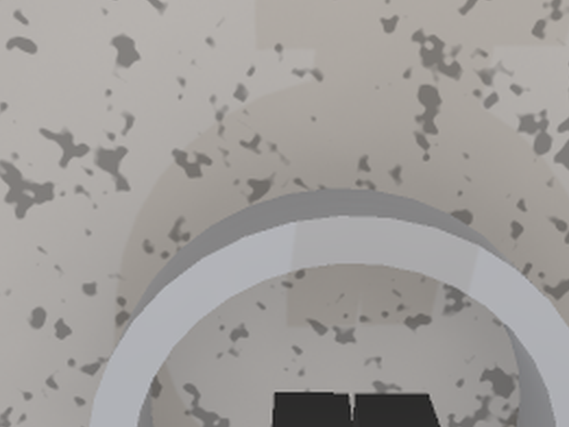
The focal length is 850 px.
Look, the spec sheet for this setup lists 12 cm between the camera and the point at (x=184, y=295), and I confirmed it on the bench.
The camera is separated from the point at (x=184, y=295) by 12 cm.
